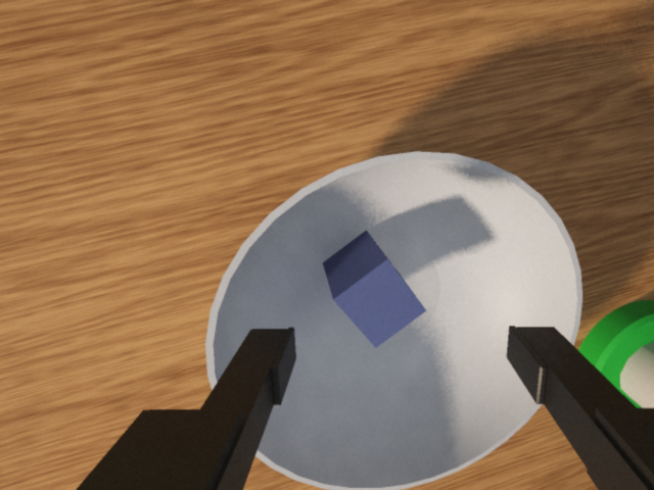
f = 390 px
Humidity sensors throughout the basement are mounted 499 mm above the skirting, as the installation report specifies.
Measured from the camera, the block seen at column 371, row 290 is 178 mm away.
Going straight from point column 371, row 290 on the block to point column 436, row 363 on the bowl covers 99 mm.
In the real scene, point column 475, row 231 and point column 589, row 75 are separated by 107 mm, point to point.
